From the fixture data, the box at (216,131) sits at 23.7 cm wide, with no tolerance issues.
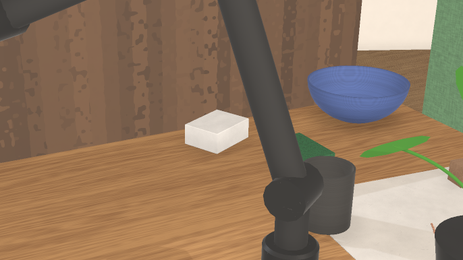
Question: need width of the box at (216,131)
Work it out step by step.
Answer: Physical span = 23.7 cm, as given
So the width is 23.7 cm.
